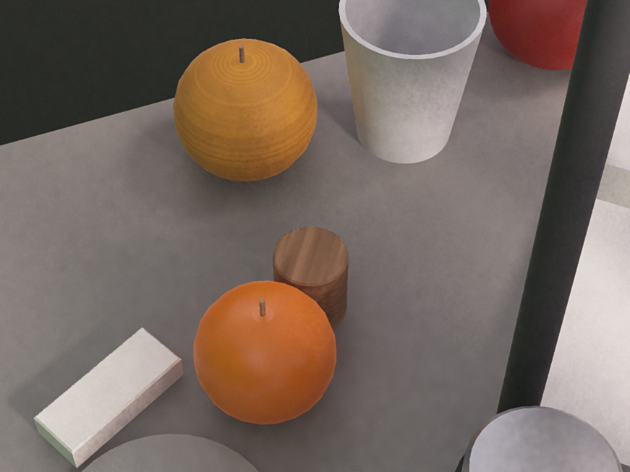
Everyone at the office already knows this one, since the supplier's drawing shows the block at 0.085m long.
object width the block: 0.037m
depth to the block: 0.691m
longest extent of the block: 0.085m
